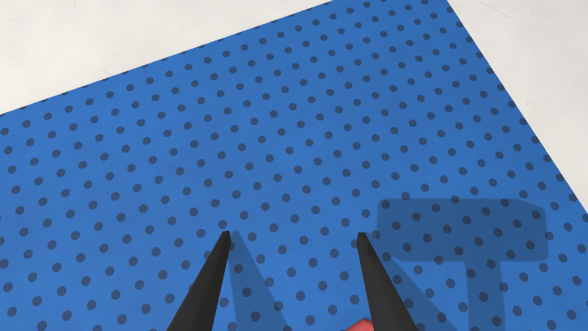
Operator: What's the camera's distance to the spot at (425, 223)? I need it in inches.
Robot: 6.2 inches
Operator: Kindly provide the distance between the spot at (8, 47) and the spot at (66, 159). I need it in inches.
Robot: 3.4 inches
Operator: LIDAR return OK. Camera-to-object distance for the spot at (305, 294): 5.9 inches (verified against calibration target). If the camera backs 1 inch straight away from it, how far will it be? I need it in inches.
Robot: 6.9 inches
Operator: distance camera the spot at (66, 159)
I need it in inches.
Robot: 6.5 inches
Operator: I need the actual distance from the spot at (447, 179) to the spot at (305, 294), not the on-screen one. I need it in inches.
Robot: 3.8 inches
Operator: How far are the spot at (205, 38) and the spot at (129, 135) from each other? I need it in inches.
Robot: 3 inches
